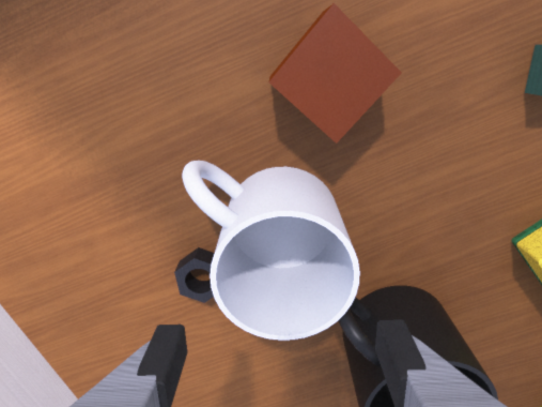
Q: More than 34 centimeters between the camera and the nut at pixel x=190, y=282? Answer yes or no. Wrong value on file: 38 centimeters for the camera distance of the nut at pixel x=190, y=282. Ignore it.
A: no
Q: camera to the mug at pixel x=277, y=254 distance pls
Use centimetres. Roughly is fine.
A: 29 centimeters
